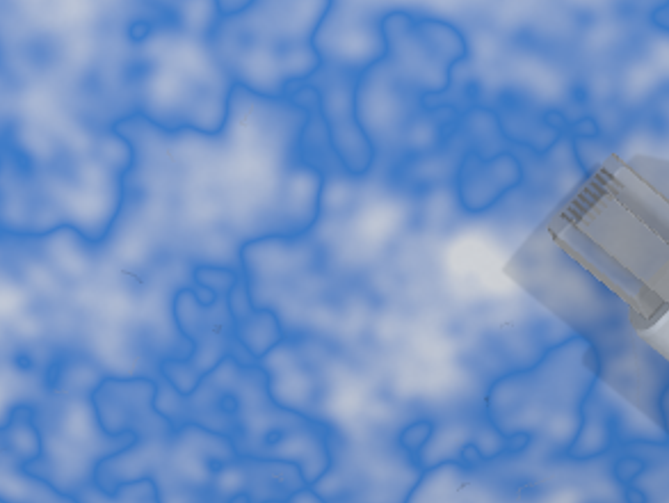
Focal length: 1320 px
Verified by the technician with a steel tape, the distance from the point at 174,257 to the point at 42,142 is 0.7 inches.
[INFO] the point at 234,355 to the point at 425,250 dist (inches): 0.9
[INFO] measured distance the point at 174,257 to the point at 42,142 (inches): 0.7
